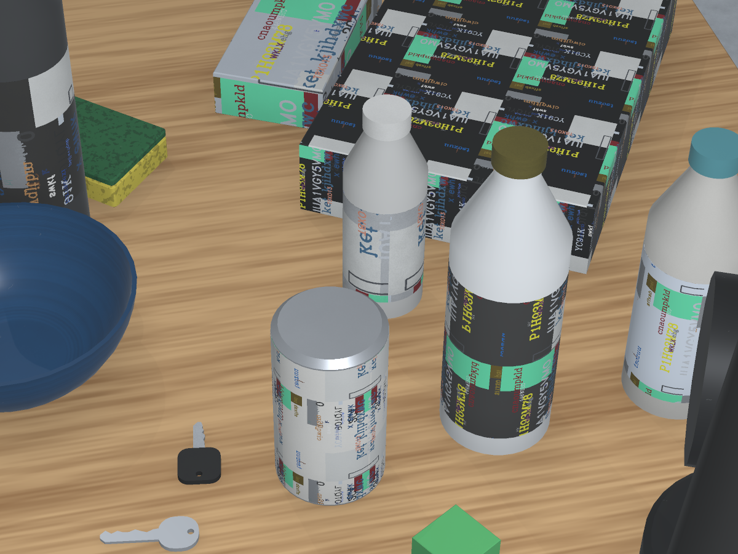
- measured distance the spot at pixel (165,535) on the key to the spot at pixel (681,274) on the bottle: 33.3 centimetres
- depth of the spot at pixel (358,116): 116.9 centimetres
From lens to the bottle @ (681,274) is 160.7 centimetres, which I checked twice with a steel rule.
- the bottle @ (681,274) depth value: 160.7 centimetres
